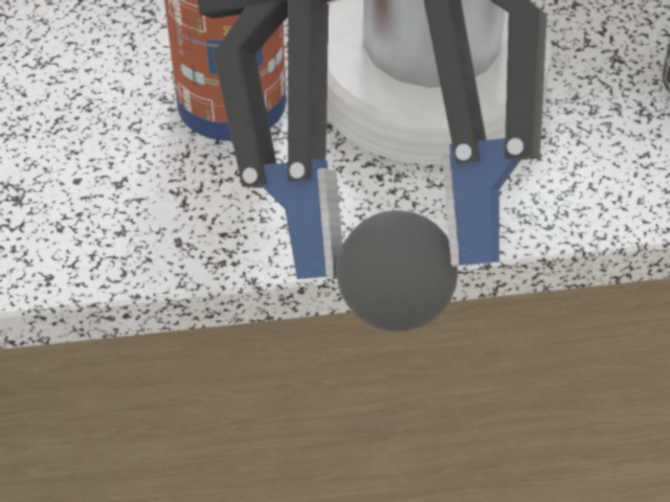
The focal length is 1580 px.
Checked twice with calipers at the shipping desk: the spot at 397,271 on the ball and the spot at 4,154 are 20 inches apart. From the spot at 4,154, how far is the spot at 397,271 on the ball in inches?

20 inches

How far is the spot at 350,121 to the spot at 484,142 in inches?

17.4 inches

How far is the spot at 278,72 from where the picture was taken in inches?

36.9 inches

